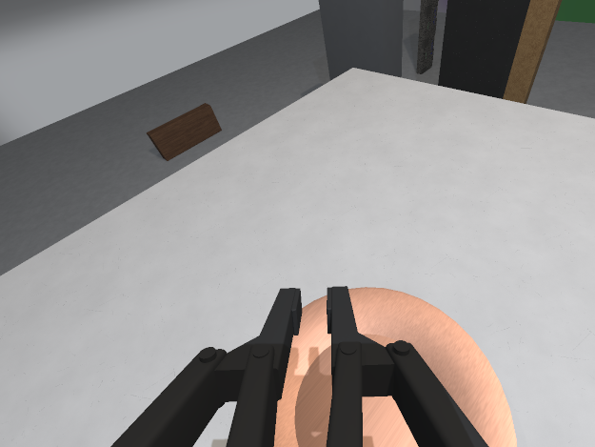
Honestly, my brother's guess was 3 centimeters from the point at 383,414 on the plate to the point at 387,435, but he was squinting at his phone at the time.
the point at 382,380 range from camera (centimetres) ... 8
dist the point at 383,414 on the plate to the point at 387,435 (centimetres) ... 2
